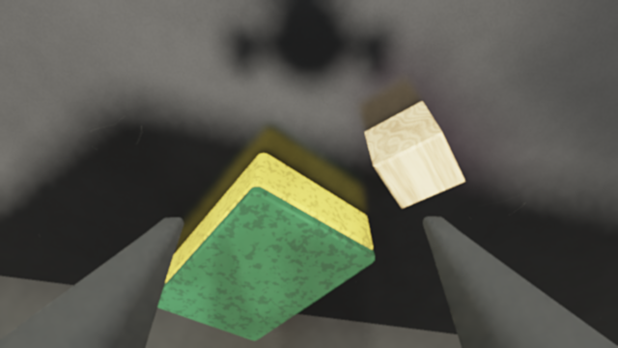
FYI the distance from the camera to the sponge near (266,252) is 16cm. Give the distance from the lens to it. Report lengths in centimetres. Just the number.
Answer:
16
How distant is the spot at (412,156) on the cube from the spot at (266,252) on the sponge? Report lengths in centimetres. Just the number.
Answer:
8.5
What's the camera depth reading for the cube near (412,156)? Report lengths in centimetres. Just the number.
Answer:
12.8
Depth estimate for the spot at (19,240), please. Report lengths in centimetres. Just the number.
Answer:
20.4
